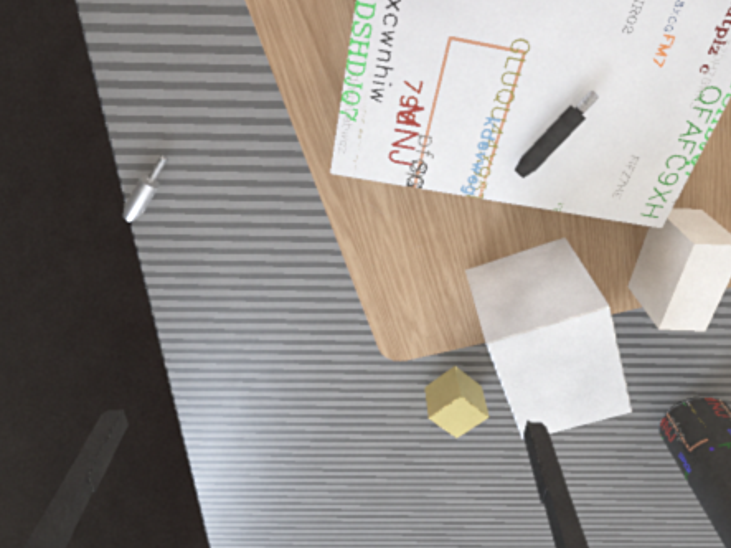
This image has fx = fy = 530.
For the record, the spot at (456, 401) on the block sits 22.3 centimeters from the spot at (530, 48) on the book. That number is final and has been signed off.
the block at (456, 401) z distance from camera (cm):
35.5
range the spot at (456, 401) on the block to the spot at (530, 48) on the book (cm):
22.3
